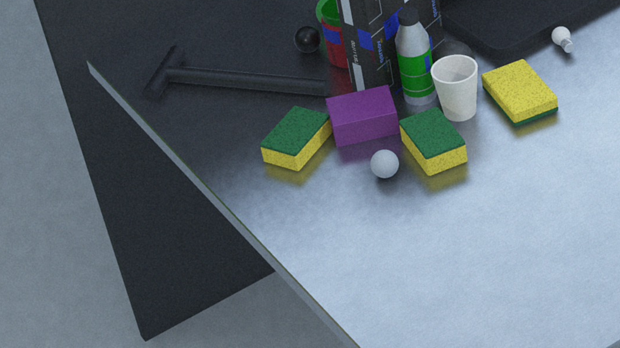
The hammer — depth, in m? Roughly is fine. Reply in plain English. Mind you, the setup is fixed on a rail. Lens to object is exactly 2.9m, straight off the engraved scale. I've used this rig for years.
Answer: The depth is 2.9m.
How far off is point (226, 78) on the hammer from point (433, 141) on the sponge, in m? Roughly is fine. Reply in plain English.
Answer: 0.4m
